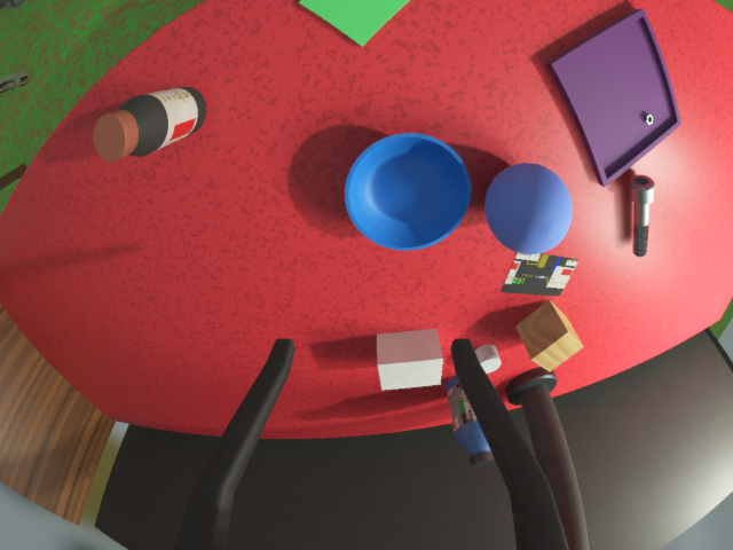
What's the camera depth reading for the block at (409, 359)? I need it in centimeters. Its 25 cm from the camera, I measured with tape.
25 cm

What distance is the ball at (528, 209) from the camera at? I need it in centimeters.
approximately 14.3 cm

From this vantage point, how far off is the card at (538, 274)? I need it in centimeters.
approximately 23.5 cm

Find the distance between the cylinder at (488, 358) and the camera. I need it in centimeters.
approximately 27.7 cm

